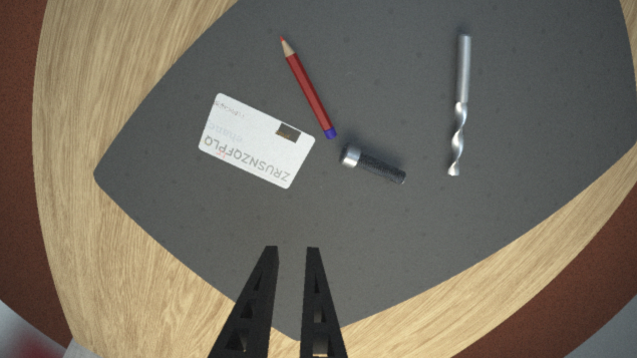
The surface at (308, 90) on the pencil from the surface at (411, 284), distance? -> 25.2 cm
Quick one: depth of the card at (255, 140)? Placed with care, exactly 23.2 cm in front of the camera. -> 23.2 cm
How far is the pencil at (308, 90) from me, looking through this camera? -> 20.4 cm
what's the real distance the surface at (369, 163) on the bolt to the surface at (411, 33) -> 10.6 cm
